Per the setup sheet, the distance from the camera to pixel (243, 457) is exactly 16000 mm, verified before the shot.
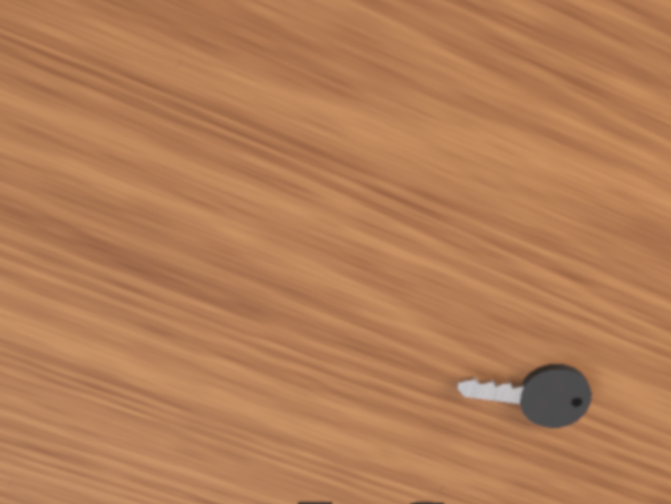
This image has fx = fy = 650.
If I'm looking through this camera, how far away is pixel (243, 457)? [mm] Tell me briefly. 16000 mm can't be right. It looks like about 244 mm.
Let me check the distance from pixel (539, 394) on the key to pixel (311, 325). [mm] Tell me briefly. Somewhere around 81 mm.
